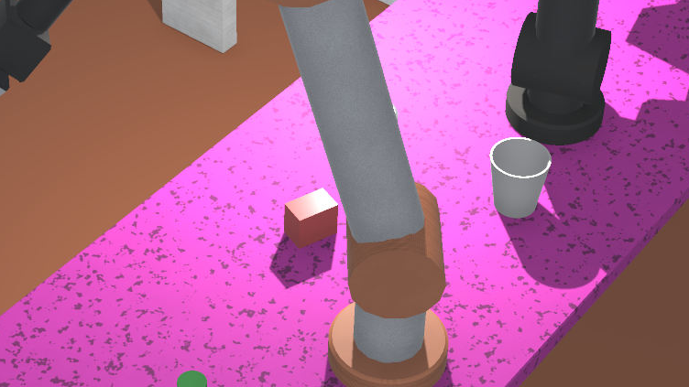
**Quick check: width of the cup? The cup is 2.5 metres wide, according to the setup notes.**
It looks closer to 0.07 metres, so I'd double-check that 2.5 metres.

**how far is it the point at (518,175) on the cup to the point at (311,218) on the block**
Somewhere around 0.29 metres.

